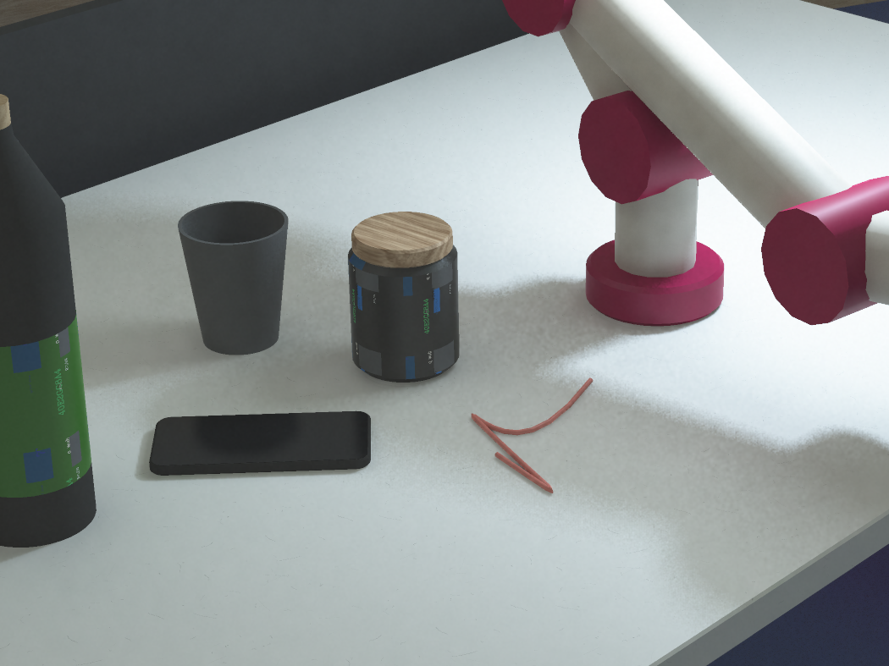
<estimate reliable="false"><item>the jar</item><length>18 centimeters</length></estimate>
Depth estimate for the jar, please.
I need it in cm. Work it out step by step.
True size ~ 13.4 cm
Edges: (401, 211), (405, 381)
Apparent size = sqrt((405 - 401)**2 + (381 - 211)**2) = 170 px
Focal length ~ 2270 px
Depth = focal length * true size / apparent size = 2270 * 13.4 / 170 = 178.9 cm
